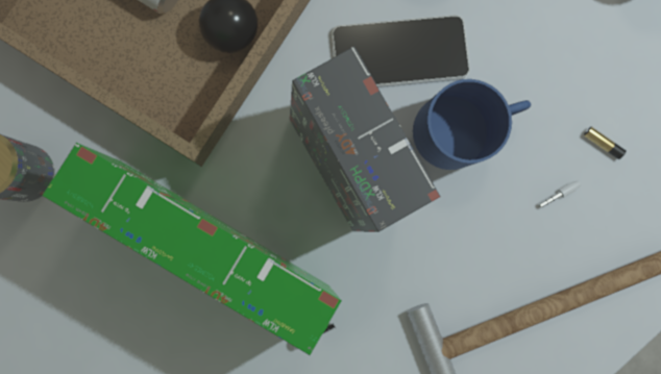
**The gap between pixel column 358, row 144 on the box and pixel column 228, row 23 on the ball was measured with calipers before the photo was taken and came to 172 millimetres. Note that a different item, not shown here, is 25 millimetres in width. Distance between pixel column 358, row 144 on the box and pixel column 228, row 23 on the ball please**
172 millimetres

